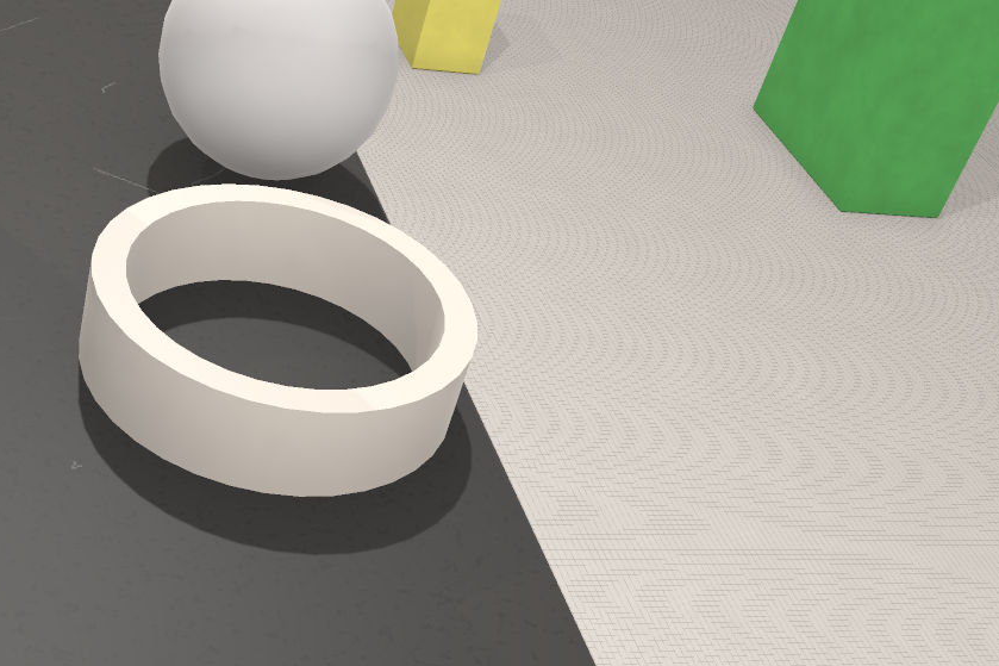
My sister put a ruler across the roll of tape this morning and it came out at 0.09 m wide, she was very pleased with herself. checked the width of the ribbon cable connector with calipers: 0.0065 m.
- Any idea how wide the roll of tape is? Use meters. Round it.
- From what you told me, 0.09 m.
